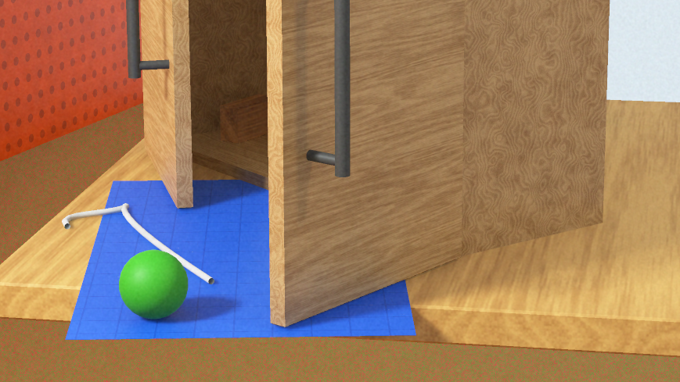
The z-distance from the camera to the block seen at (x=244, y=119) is 1.9 m.
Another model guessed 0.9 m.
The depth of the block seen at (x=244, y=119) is 1.9 m.
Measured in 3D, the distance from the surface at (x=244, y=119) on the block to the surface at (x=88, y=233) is 0.3 m.
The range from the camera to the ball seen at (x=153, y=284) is 1.4 m.
